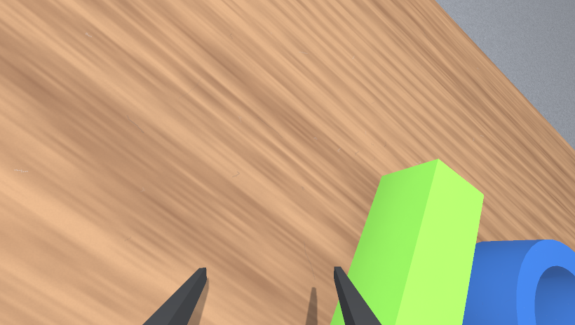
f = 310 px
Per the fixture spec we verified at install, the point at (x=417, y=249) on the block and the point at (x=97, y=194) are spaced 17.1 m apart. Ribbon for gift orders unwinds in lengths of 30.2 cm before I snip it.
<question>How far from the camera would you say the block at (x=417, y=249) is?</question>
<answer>I'd estimate 17.1 cm.</answer>
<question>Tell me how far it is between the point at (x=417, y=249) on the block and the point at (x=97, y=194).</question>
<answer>I think there's been a mix-up: it looks like 17.1 cm, not 17.1 m.</answer>
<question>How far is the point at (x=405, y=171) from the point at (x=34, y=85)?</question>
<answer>I get 22.5 cm.</answer>
